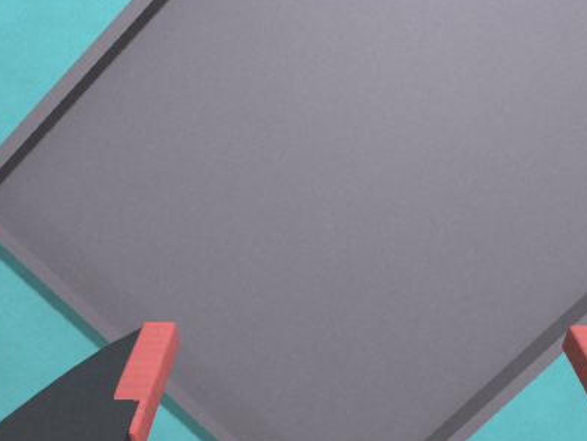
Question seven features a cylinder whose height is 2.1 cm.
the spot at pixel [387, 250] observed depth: 21.4 cm.
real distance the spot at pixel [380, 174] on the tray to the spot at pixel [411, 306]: 5.9 cm.
